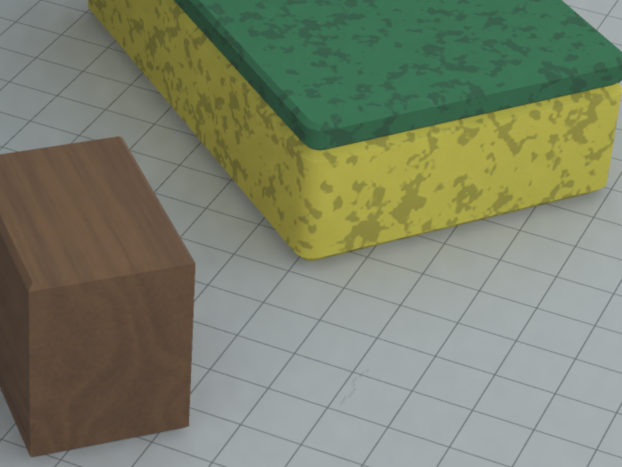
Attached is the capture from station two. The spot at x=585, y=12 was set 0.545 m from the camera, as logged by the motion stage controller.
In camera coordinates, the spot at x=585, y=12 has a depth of 0.545 m.
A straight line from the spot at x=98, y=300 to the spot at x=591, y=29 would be 0.136 m long.
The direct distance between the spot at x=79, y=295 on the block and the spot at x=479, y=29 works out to 0.123 m.
